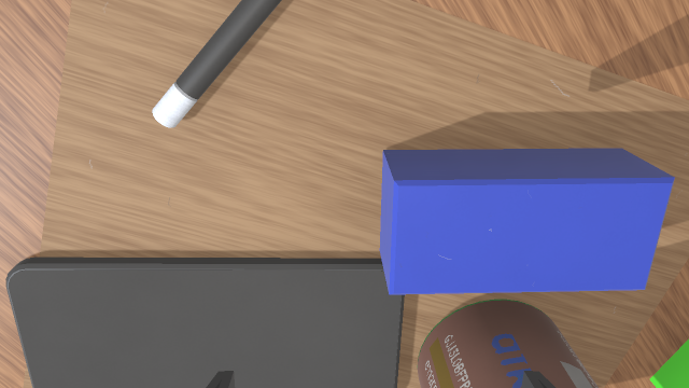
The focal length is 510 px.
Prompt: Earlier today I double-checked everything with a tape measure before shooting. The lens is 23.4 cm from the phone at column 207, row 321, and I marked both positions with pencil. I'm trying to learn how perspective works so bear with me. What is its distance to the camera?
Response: 23.4 cm

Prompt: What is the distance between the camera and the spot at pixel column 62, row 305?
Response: ~22.8 cm

